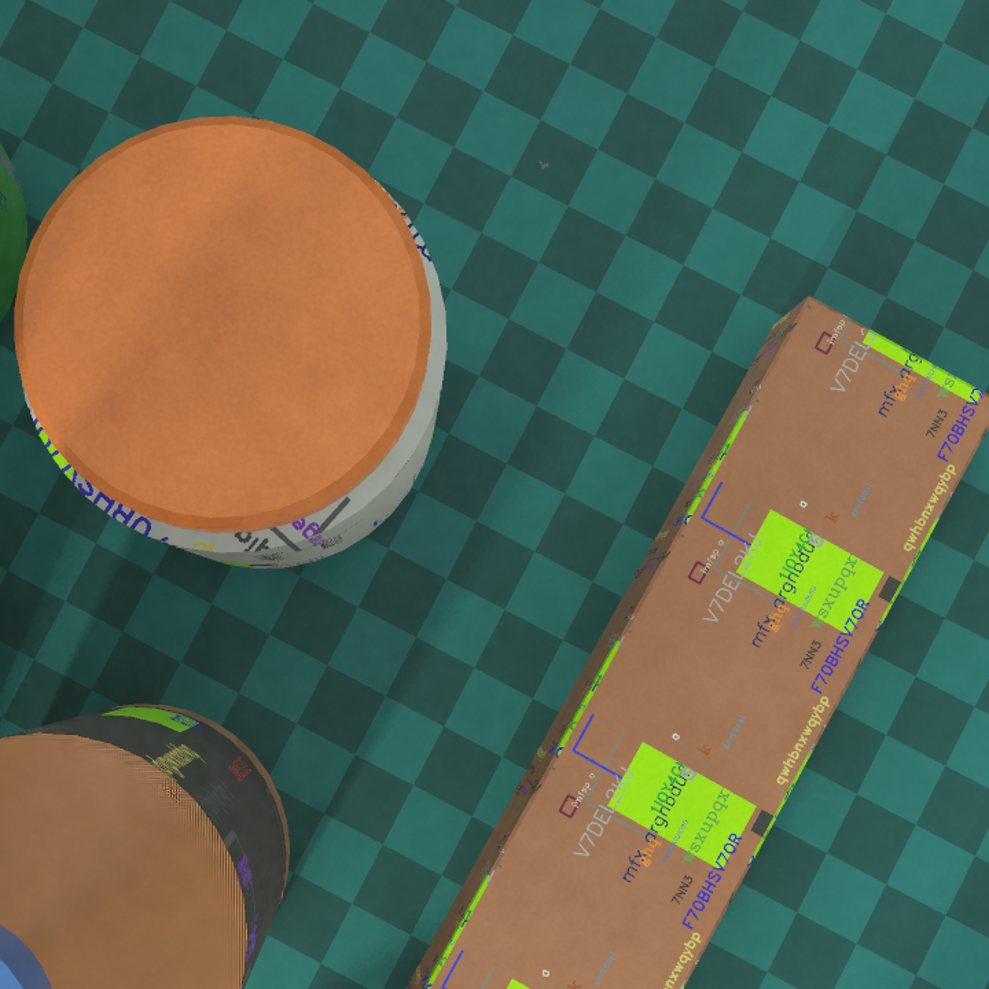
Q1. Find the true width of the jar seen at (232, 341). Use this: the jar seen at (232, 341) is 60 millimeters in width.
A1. 60 millimeters.

